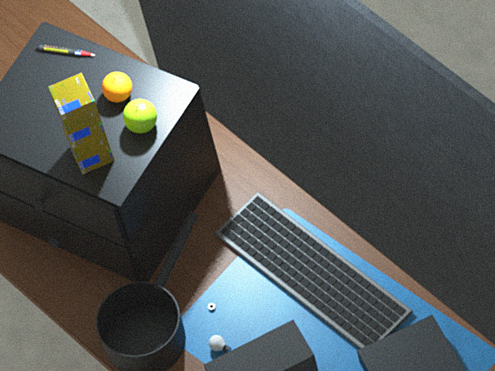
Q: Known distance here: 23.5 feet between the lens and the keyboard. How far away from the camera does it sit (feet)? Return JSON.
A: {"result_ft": 23.5}
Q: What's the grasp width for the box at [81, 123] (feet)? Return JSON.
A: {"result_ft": 0.3}
